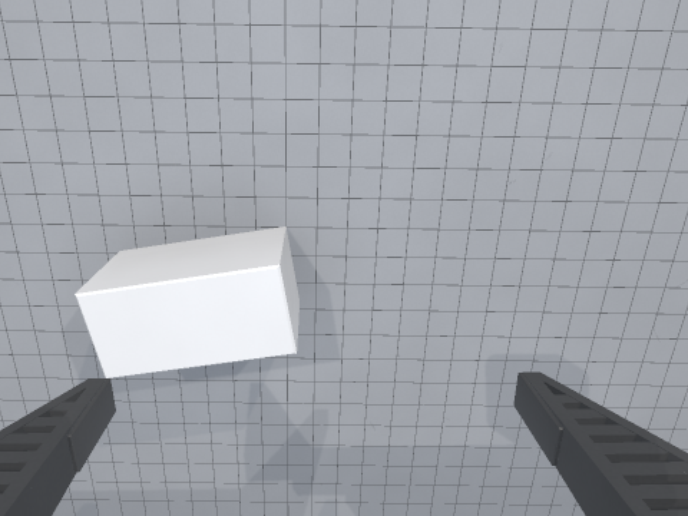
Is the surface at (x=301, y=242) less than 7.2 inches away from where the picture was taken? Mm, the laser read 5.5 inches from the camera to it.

yep

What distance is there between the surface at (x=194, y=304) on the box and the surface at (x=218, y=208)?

1.3 inches

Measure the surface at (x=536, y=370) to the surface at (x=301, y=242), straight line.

3.4 inches

